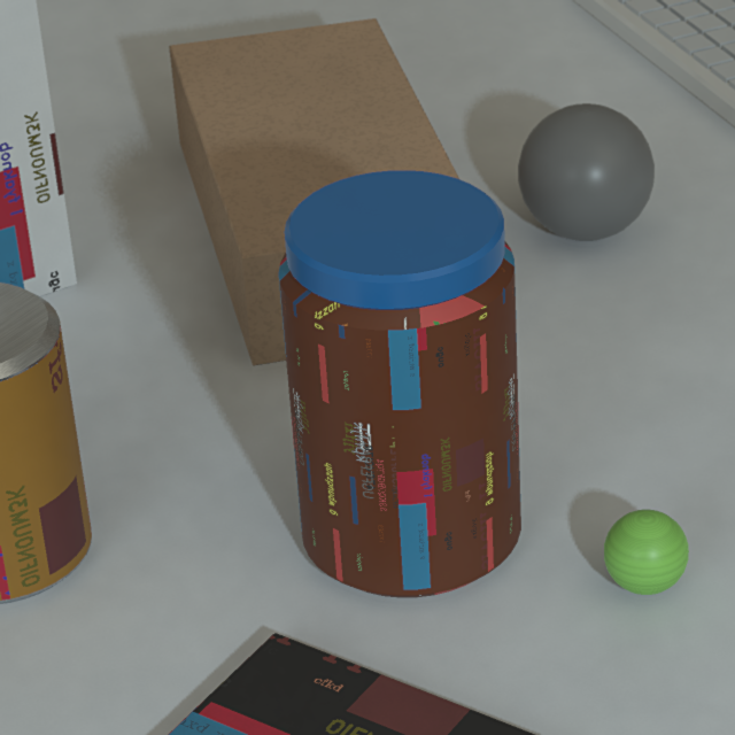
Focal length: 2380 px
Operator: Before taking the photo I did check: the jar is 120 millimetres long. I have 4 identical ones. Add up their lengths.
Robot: That would be 480 millimetres.
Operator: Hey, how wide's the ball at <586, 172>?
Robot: 47 millimetres
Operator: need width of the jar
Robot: 63 millimetres wide.
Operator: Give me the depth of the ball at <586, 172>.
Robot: The depth is 813 millimetres.
